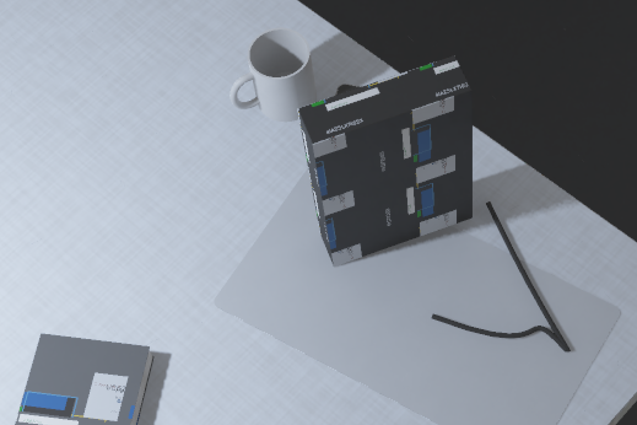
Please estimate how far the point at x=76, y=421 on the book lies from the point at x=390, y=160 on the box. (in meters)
approx. 0.49 m
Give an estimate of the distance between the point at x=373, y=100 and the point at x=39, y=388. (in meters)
approx. 0.54 m
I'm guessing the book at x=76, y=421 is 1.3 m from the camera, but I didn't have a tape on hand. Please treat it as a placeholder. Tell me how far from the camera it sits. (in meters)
approx. 1.84 m
